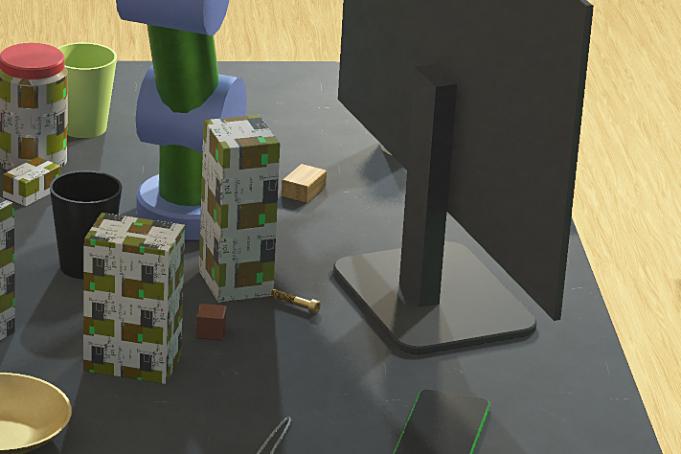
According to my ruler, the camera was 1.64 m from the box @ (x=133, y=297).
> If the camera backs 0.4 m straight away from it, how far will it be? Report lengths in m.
2.04
